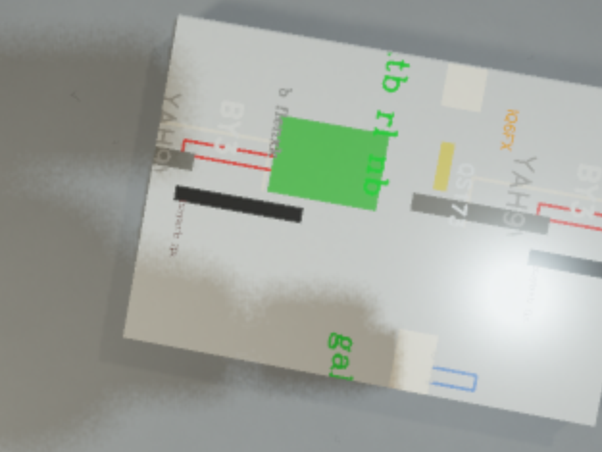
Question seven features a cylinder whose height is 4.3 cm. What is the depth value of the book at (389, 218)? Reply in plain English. The depth is 27.6 cm.
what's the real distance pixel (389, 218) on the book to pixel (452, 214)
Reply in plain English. About 2.5 cm apart.
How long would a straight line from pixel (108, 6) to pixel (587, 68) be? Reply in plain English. They're about 20.1 cm apart.
